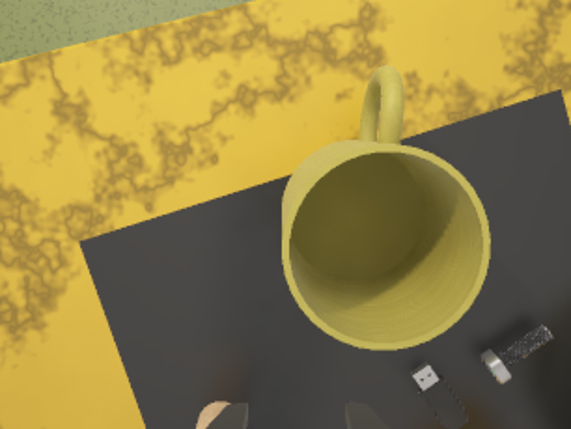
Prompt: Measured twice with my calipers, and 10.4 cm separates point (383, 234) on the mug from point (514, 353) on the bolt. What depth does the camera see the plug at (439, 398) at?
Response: It's 29.9 cm away.

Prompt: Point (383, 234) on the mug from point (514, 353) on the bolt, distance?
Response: Straight line: 10.4 cm.

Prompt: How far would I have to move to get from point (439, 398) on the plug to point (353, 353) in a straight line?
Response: 5.7 cm

